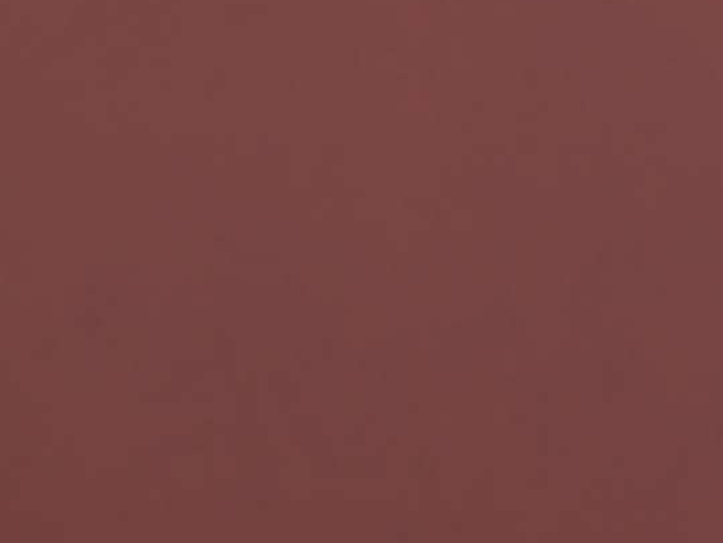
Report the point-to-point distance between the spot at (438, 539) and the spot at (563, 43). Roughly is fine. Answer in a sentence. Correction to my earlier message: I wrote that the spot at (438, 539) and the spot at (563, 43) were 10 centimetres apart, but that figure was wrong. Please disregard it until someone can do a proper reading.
The vector from the spot at (438, 539) to the spot at (563, 43) has a length of 8 centimetres.
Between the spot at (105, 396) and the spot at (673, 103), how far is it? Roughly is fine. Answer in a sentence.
Between the spot at (673, 103) and the spot at (105, 396), the distance is 13 centimetres.
